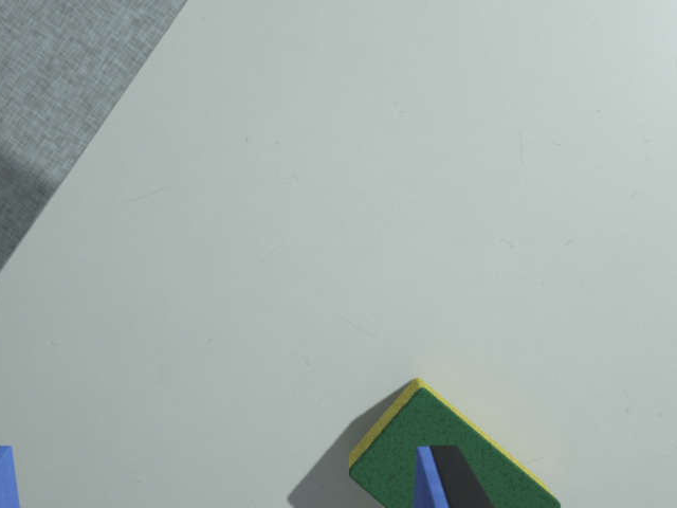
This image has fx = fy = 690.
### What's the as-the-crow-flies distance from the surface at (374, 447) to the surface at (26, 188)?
~0.97 metres.

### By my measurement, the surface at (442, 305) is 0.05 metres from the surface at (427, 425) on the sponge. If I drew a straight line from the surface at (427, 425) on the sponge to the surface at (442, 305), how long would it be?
0.05 metres.

